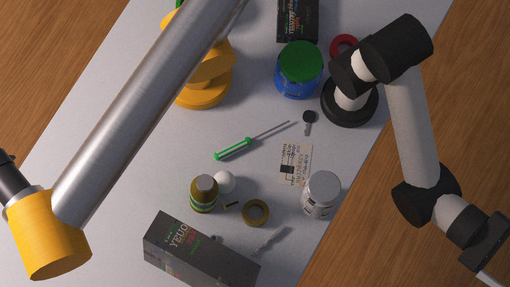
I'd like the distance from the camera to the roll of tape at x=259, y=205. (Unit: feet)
7.5 feet

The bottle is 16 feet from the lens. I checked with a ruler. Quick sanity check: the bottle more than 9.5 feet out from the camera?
yes

